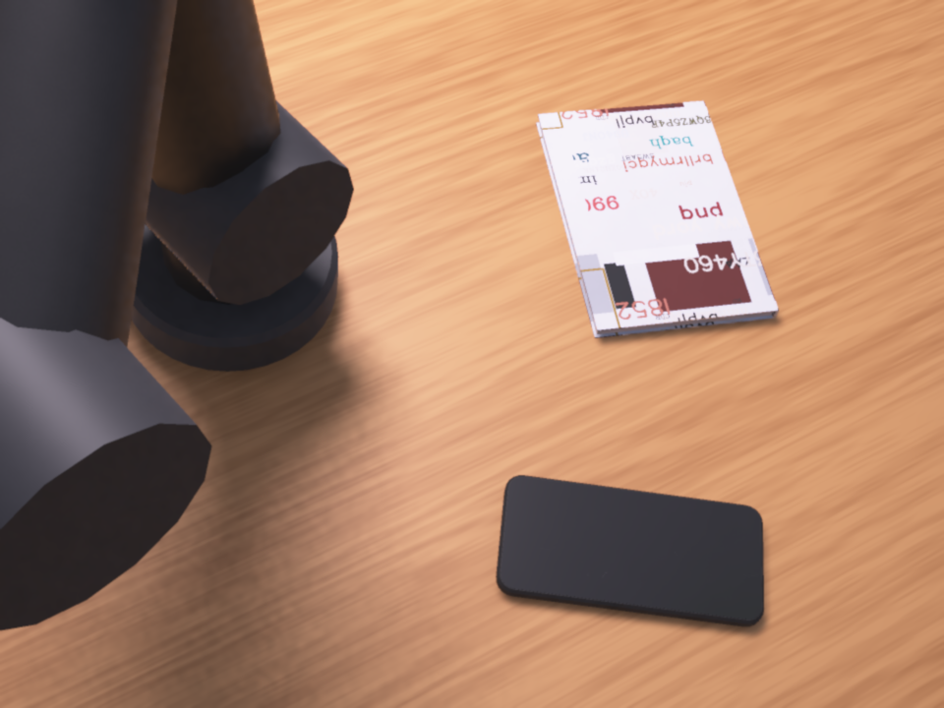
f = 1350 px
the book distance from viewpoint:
88 cm
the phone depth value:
76 cm
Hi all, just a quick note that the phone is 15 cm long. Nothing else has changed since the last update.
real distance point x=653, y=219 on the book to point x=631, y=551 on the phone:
23 cm
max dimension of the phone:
15 cm
